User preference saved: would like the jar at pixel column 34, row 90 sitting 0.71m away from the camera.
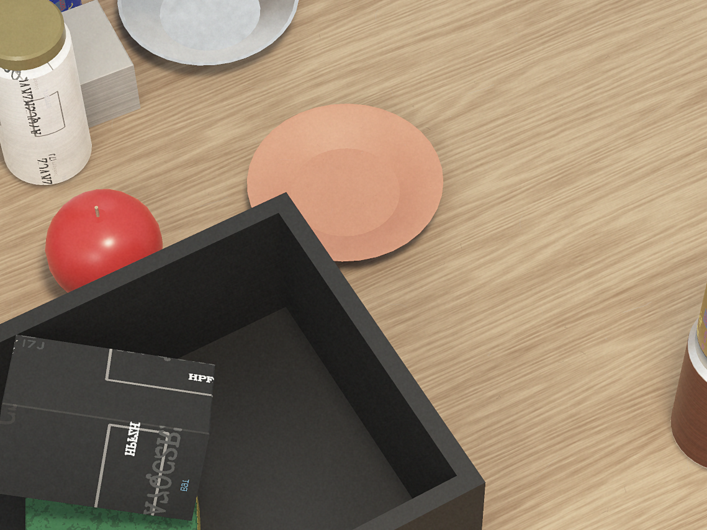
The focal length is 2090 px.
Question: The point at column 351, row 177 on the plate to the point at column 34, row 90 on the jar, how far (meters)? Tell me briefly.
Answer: Looks like 0.25m.

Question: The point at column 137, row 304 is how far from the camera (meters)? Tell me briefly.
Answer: About 1.42m from the camera.

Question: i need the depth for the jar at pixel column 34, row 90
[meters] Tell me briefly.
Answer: It's roughly 1.49m from the lens.

